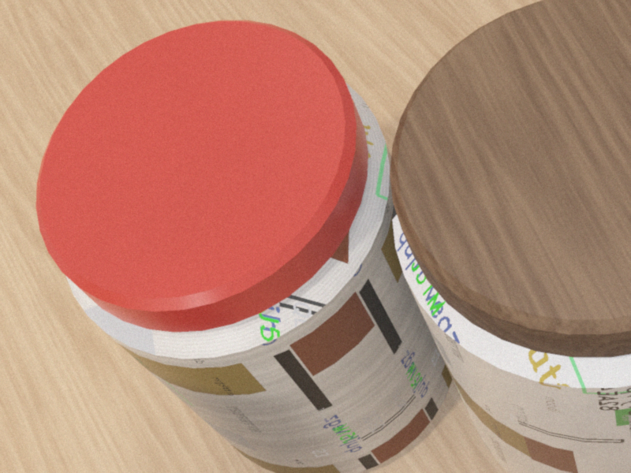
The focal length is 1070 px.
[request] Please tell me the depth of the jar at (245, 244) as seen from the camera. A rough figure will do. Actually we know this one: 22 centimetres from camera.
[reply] The stated value is 22 centimetres.
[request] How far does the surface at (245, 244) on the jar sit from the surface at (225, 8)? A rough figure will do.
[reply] 22 centimetres
